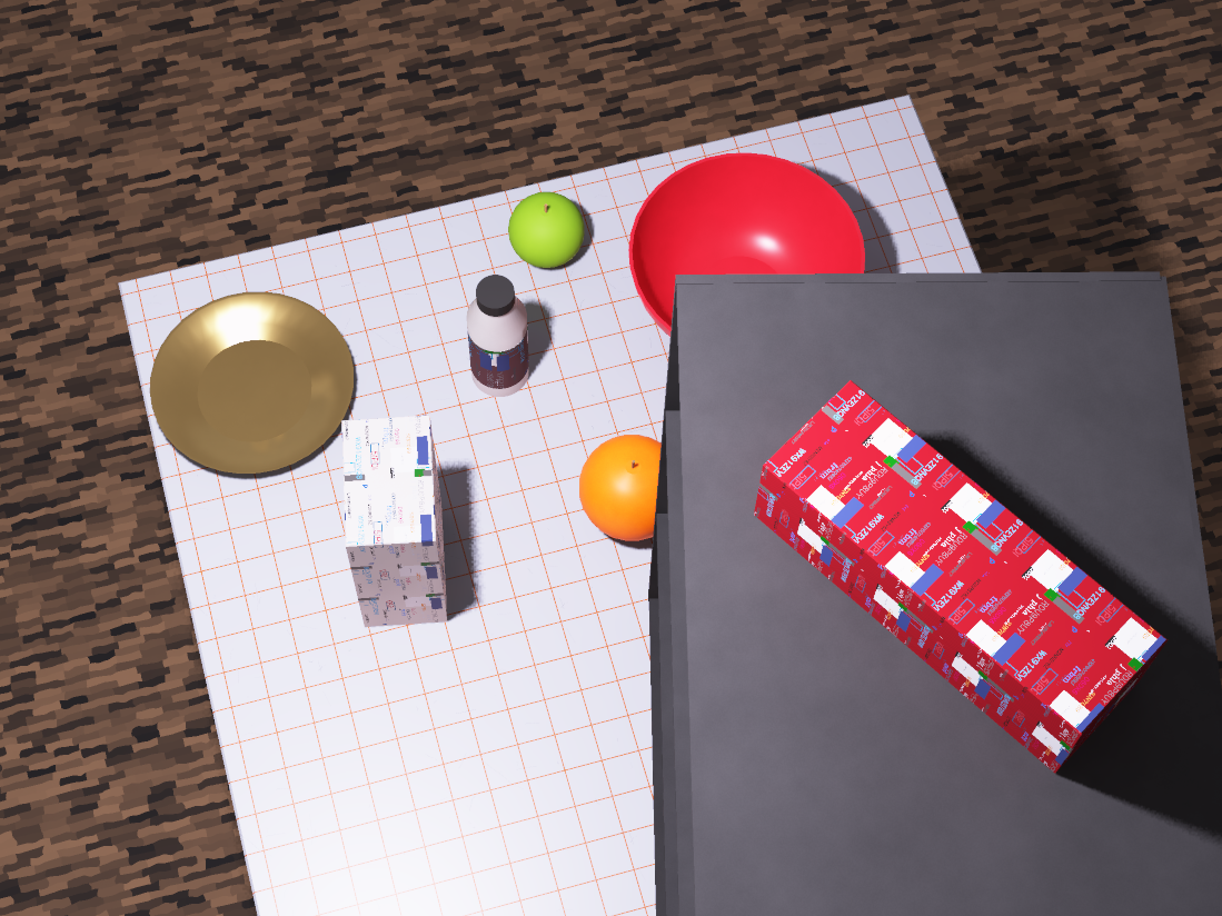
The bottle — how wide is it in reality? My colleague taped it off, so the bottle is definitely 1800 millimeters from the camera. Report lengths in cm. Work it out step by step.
Distance ≈ 180.0 cm (your figure)
Edges: (468, 336), (527, 334)
Size in pixels = √((527 - 468)² + (336 - 334)²) = 59 px
Focal length ≈ 2230 px
Actual size = distance × size in pixels / focal length = 180.0 × 59 / 2230 = 4.8 cm
